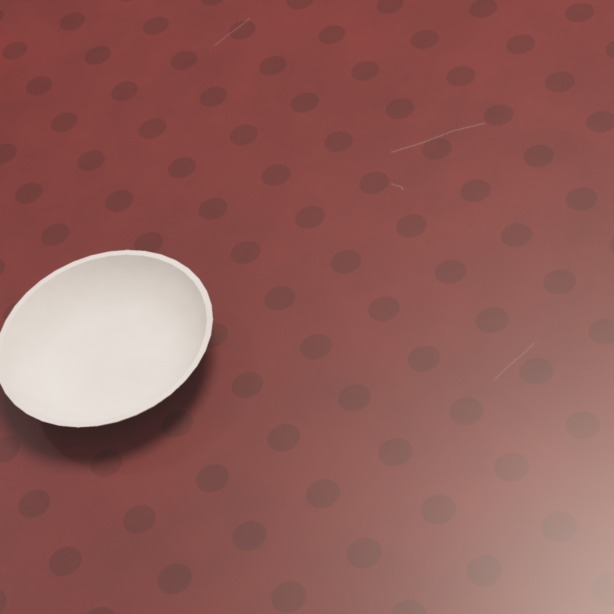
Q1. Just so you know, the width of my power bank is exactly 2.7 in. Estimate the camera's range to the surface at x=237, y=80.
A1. 41.4 in

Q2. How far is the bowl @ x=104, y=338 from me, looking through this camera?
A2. 36.9 in

